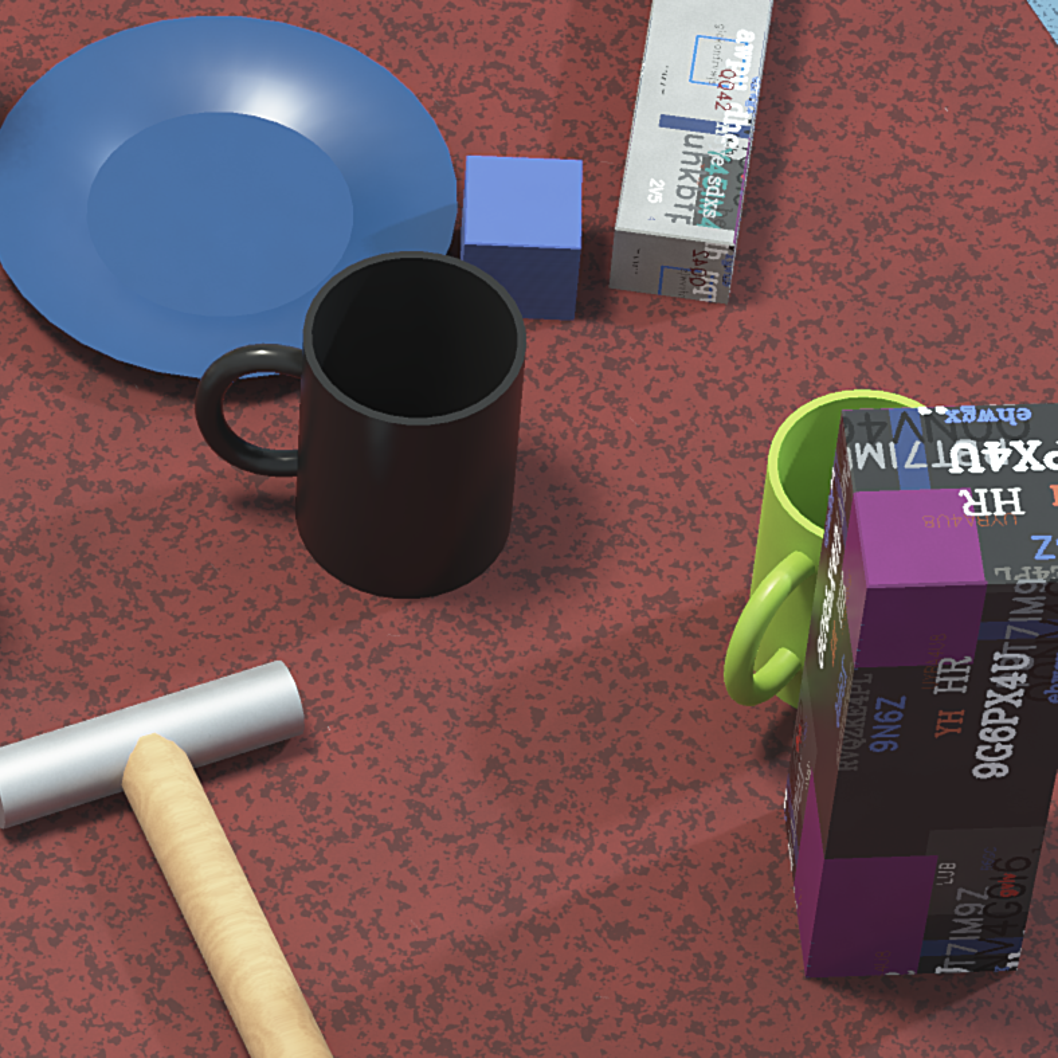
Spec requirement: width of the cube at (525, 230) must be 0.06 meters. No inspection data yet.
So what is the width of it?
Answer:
0.04 meters
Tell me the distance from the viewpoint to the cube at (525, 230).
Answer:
2.4 meters
